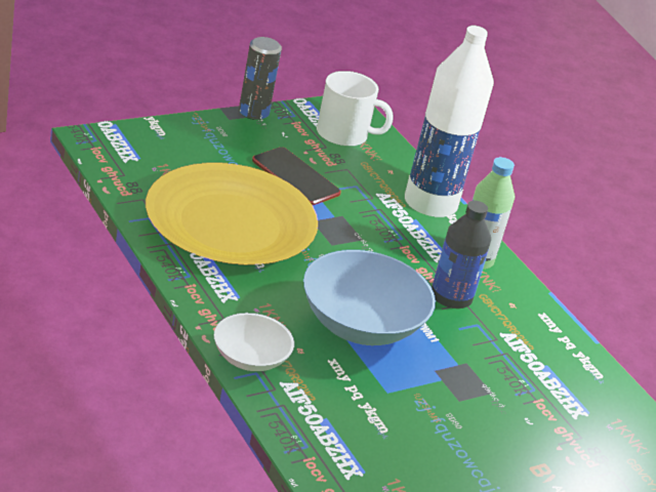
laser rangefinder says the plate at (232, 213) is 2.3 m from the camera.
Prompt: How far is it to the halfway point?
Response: That would be 1.15 m.

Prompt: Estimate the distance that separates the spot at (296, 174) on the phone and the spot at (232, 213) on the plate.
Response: 0.17 m

